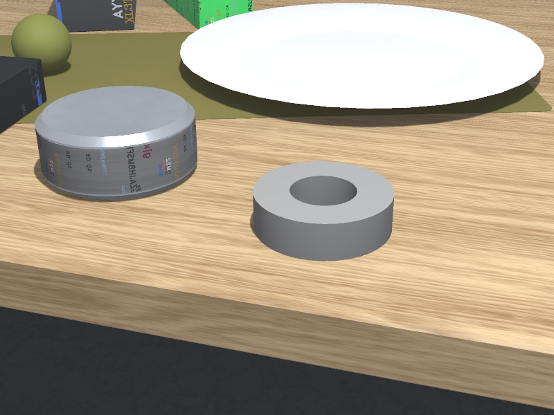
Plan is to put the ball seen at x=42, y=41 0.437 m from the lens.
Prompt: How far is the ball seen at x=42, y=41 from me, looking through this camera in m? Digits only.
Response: 0.576

